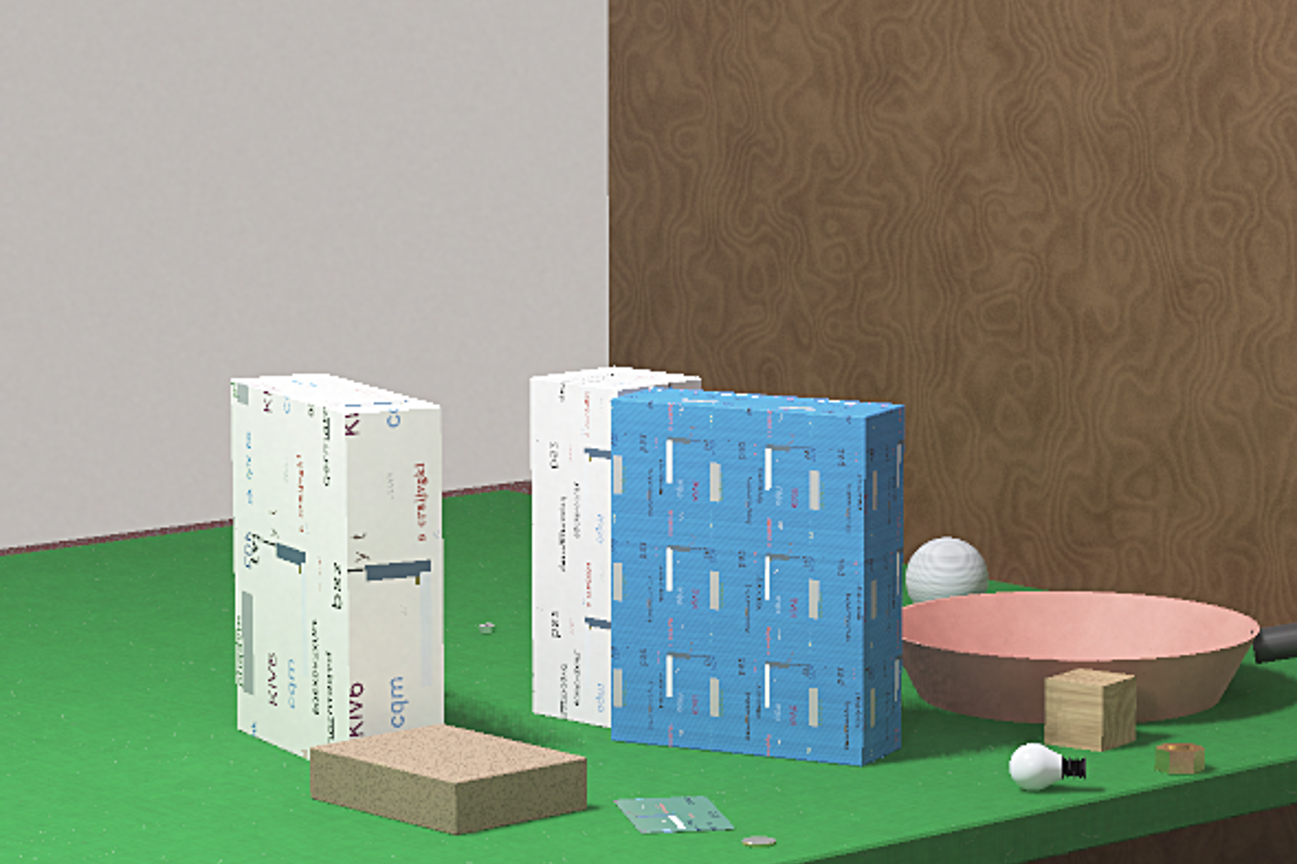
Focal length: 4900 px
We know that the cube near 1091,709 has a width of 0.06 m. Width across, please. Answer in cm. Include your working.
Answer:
True span = 6.0 cm (as stated)
Answer: 6.0 cm
